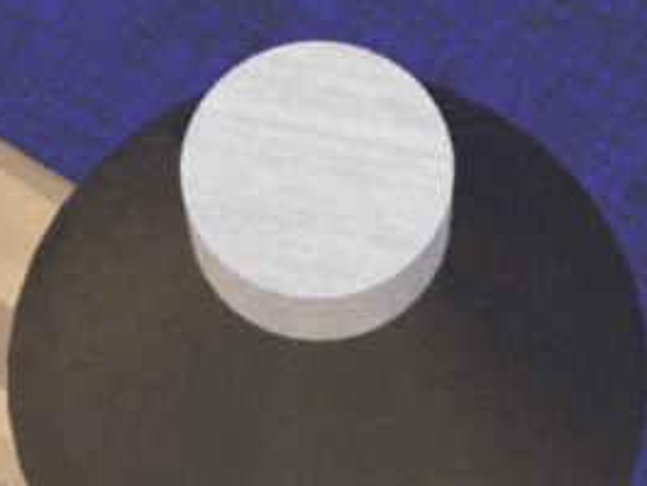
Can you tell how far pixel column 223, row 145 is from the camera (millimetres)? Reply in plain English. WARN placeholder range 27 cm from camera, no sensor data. Its depth is about 313 mm.
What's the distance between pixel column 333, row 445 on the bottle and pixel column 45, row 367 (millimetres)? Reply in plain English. Straight line: 52 mm.
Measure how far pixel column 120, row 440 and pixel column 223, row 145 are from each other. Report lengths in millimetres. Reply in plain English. I get 59 mm.
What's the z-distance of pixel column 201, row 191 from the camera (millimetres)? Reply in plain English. It's roughly 312 mm from the lens.
